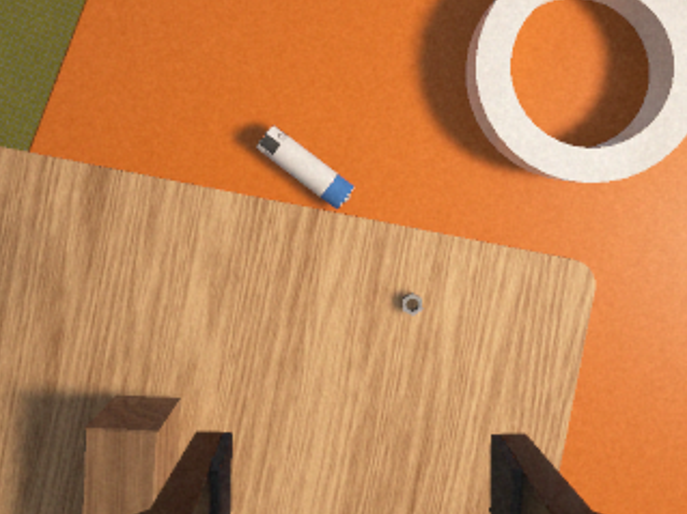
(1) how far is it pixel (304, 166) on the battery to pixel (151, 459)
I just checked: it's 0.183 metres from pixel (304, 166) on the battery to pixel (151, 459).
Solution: 0.183 metres
